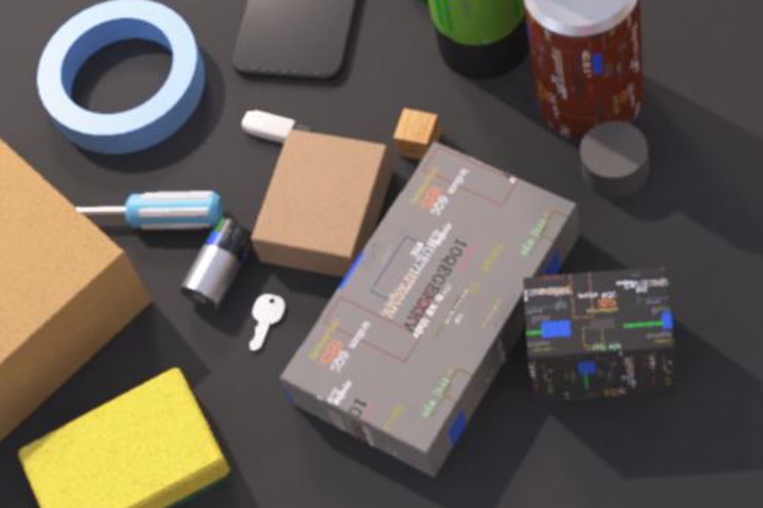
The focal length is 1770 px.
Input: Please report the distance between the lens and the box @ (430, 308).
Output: The camera is 101.3 centimeters from the box @ (430, 308).
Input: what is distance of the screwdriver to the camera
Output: Approximately 109.2 centimeters.
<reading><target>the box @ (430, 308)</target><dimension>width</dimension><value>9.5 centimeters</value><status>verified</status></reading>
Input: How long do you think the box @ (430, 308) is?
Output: It's 16.5 centimeters long.
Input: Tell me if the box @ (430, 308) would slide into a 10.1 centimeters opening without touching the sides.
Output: Yes
